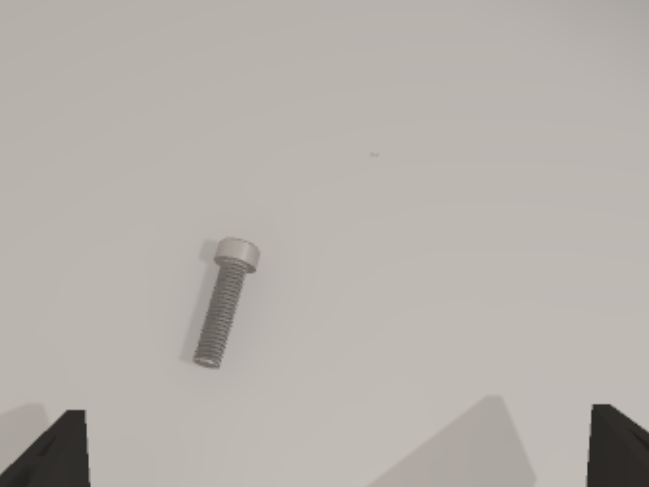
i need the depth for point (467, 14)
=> 22.7 cm
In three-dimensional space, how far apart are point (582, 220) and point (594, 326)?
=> 2.5 cm
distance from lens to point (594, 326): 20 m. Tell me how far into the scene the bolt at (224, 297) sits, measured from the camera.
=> 18.7 cm
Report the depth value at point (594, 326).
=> 20 m can't be right. It looks like about 20.3 cm.
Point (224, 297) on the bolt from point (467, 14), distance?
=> 9.8 cm
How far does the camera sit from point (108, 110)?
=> 20.7 cm
